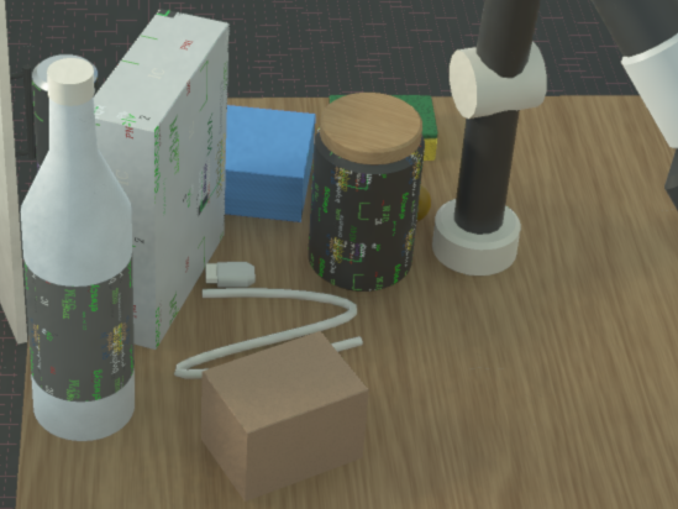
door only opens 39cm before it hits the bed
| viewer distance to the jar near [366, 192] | 138cm. |
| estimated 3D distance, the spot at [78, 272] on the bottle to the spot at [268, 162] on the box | 33cm. |
